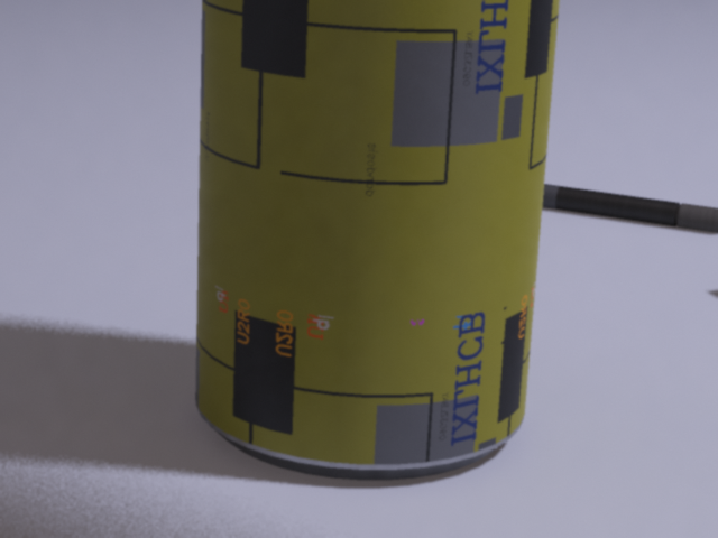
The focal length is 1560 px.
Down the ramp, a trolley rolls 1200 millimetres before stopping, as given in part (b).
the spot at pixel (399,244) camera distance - 270 millimetres
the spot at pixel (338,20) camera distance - 259 millimetres
